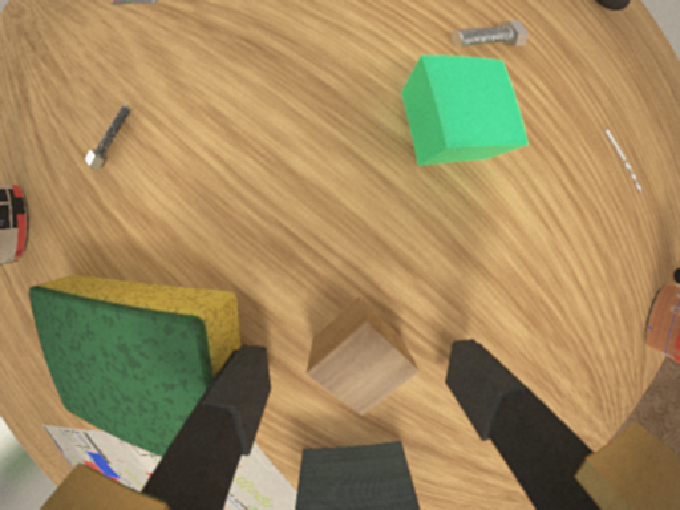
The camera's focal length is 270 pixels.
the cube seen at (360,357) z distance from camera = 74 mm
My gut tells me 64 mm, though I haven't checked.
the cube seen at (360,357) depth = 74 mm
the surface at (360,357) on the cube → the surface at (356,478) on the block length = 65 mm
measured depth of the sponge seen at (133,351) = 64 mm
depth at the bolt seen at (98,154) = 81 mm
